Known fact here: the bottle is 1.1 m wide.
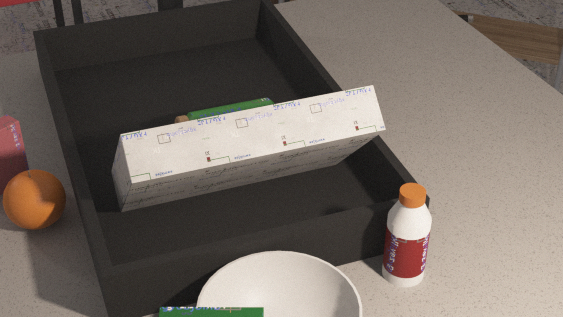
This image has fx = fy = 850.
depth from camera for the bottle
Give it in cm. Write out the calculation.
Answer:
1.1 m can't be right, so I'll go by the picture.
True size ~ 5.0 cm
Edge pixels: (386, 232), (429, 237)
Size in pixels = sqrt((429 - 386)**2 + (237 - 232)**2) = 43 px
Distance = focal length * true size / size in pixels = 850 * 5.0 / 43 = 98.8 cm
